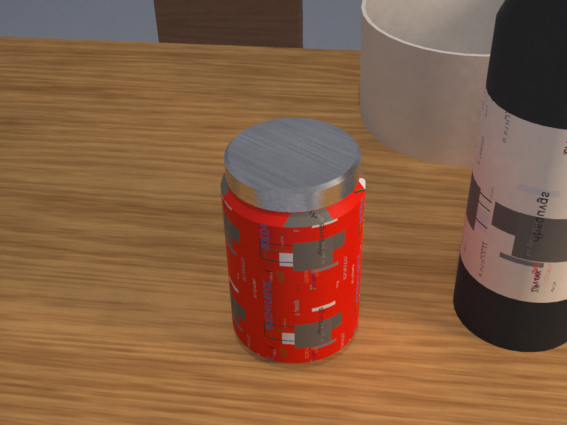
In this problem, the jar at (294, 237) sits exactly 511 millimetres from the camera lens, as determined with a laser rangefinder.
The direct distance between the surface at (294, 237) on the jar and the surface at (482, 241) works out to 149 millimetres.
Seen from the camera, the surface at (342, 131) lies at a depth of 548 millimetres.
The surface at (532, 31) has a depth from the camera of 461 millimetres.
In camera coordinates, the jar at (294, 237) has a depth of 511 millimetres.
